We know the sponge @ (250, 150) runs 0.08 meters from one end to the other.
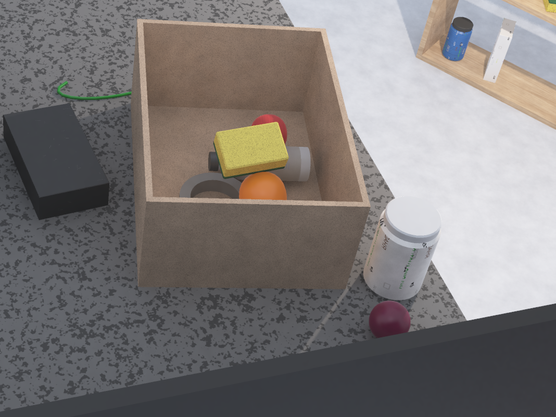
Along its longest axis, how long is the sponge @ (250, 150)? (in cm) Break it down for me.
Real size = 8.0 cm, as given
Answer: 8.0 cm
